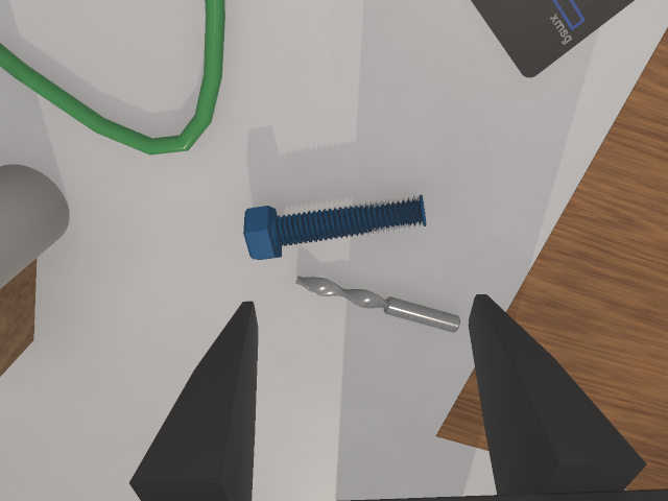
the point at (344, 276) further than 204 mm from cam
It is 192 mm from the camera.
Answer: no
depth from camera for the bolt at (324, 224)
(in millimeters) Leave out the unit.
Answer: 170
